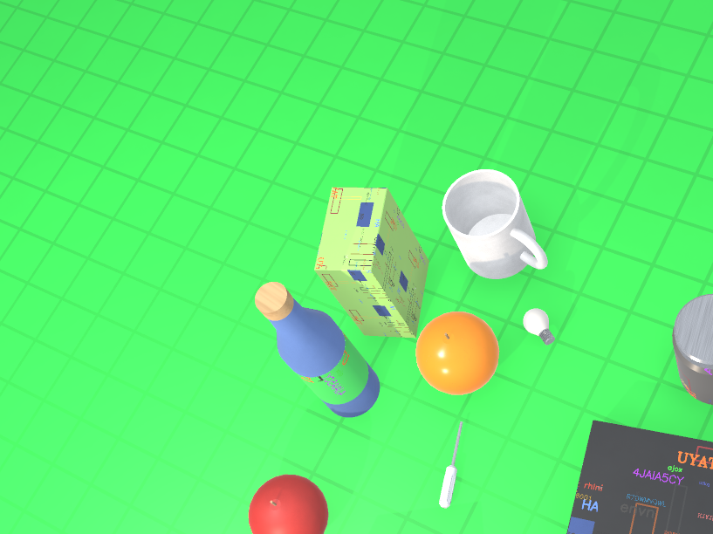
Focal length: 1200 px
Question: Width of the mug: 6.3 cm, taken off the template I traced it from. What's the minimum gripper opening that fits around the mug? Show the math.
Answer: Actual size ≈ 6.3 cm (your figure)
There's nothing to calculate: the width is 6.3 cm.
